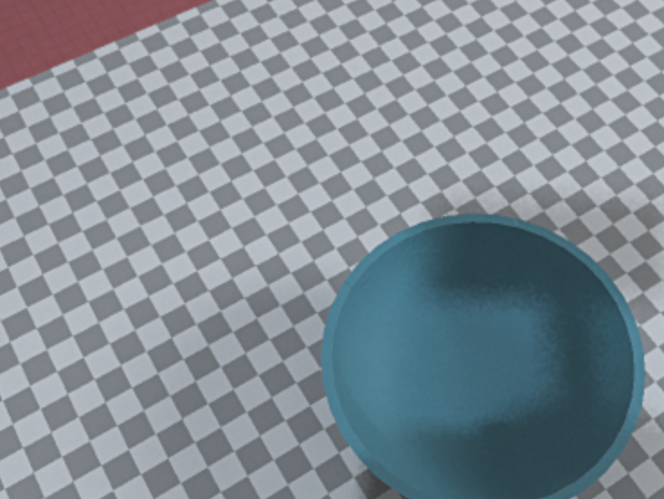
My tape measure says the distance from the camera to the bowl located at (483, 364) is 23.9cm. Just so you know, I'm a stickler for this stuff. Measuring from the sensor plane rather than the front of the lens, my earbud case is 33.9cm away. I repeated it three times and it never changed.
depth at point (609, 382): 21.9cm
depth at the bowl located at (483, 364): 23.9cm
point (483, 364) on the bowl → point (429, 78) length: 11.8cm
